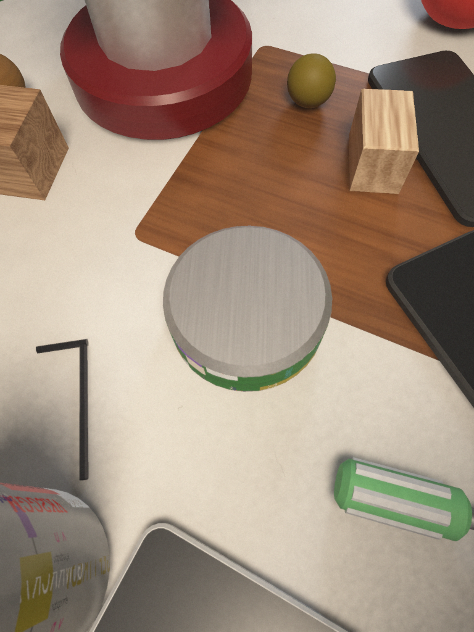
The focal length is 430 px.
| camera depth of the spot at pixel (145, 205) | 28 cm |
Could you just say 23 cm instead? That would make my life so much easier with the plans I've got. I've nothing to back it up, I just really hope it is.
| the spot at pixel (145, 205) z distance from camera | 28 cm |
